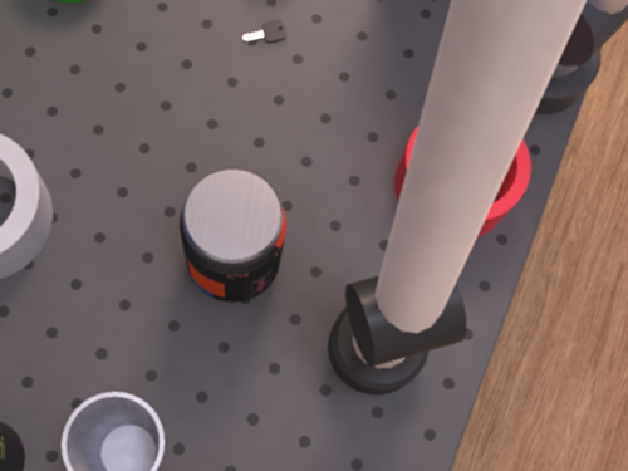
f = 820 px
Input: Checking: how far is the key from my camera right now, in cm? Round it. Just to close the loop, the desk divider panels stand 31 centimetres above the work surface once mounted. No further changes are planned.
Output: 71
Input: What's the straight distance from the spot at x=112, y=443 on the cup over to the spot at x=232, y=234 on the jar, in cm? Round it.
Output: 19
